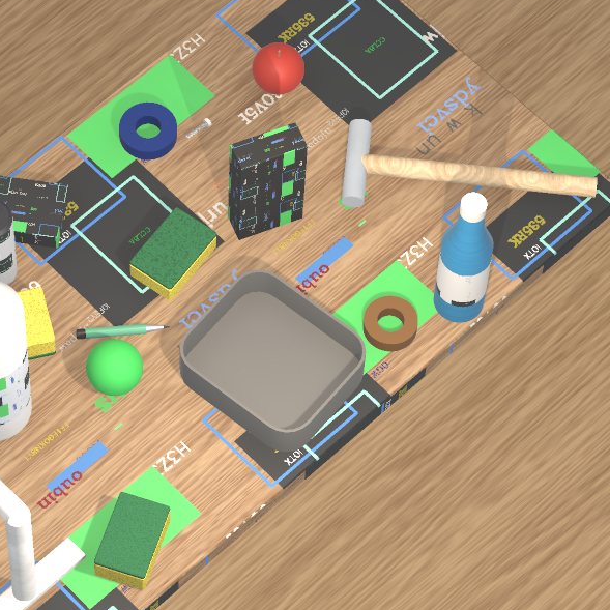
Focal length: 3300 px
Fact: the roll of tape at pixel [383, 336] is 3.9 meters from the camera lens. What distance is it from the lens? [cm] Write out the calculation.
Depth ≈ 390.0 cm (as stated)
Answer: 390.0 cm
